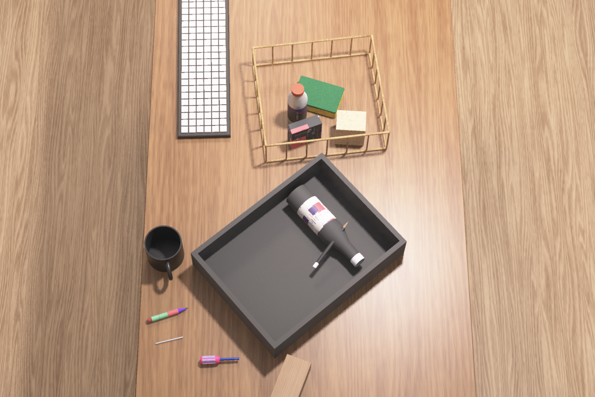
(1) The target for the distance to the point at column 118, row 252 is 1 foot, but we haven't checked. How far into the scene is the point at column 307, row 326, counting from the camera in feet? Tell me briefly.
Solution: It's 9.1 feet away.
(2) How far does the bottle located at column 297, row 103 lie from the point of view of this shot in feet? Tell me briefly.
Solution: It's roughly 9.6 feet from the lens.
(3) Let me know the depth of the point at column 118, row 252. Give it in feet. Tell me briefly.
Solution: It's 12.3 feet away.
